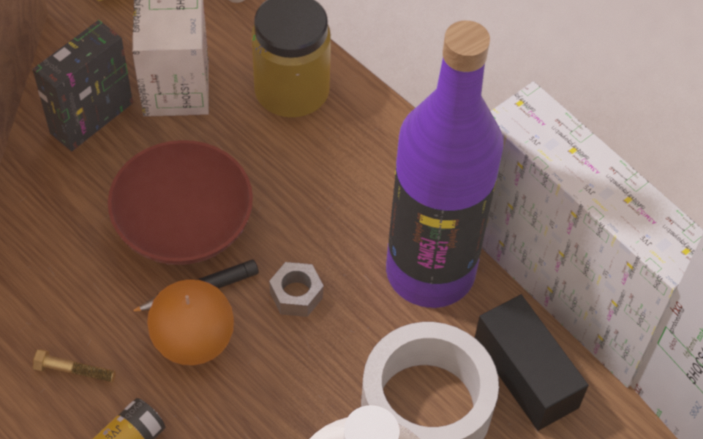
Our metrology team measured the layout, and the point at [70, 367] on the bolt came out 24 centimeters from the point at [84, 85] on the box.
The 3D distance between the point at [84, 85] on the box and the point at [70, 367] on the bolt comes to 24 centimeters.
